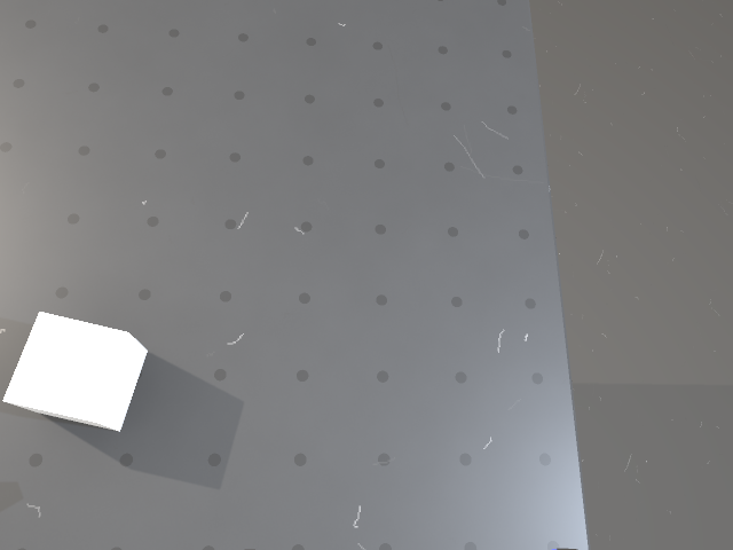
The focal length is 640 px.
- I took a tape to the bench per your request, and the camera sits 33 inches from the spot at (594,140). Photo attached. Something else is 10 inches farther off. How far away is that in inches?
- 43 inches
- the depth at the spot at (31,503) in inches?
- ~8.3 inches
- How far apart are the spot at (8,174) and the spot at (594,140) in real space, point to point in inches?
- ~29.4 inches
